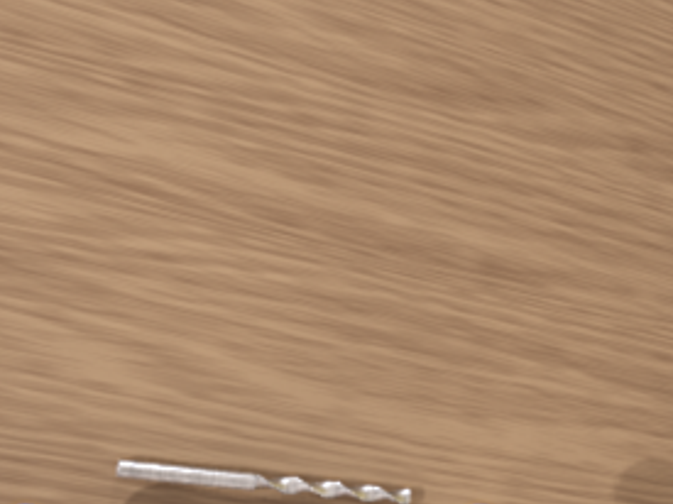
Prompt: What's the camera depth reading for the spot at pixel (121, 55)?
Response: 13.4 centimetres

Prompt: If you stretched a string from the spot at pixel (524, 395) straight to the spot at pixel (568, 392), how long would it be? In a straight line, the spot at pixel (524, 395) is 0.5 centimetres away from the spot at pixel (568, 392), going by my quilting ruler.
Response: 0.5 centimetres

